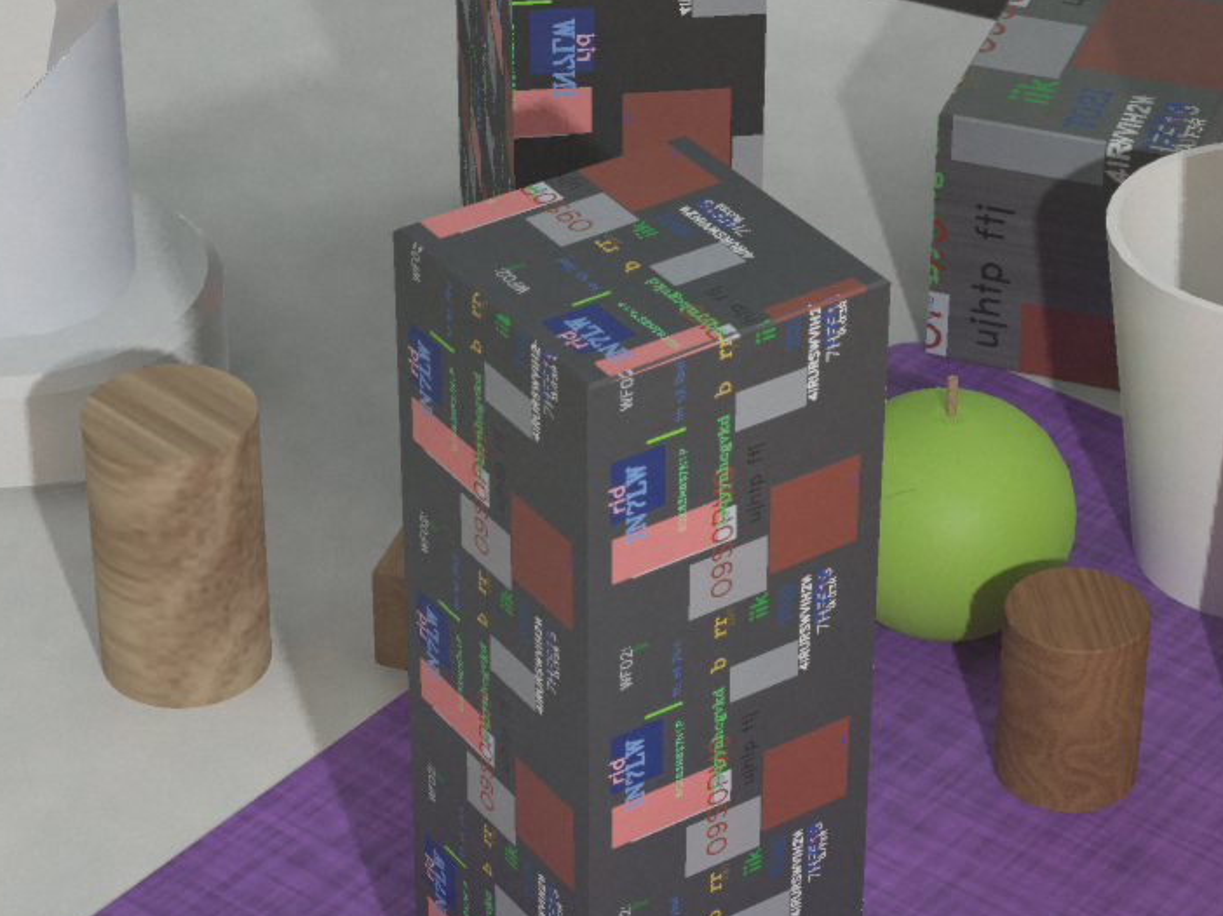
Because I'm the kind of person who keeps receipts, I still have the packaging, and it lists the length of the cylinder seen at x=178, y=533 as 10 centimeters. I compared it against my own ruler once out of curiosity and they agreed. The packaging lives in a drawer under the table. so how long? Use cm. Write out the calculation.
Real span = 10.0 cm (from the question)
No estimate is needed, so the answer is 10.0 cm.
